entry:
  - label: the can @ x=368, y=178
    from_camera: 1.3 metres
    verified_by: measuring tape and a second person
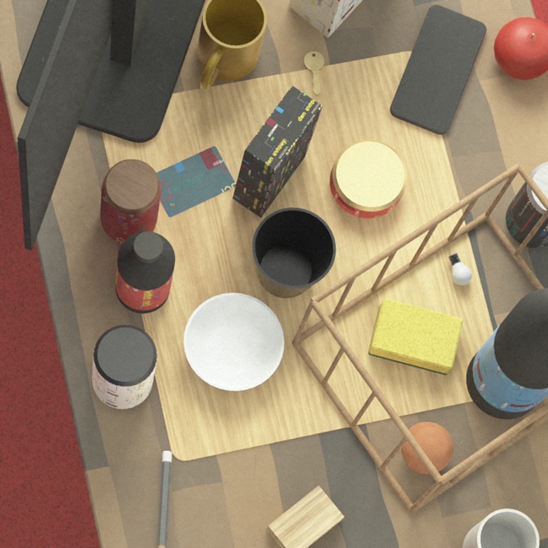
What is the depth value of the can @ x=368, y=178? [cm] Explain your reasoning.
Distance = 130.0 cm (from the question)
Answer: 130.0 cm
